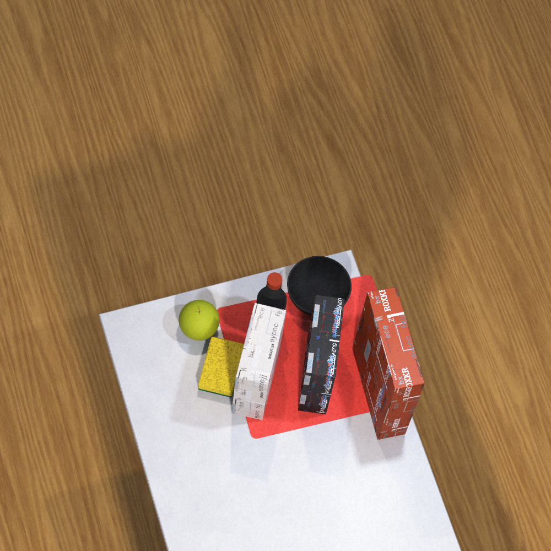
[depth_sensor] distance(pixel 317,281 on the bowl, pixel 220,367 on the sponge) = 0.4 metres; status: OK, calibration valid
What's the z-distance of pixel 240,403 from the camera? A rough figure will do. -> approximately 4.6 metres
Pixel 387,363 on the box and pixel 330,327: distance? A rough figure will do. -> approximately 0.2 metres
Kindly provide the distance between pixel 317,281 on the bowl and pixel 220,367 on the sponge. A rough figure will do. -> 0.4 metres
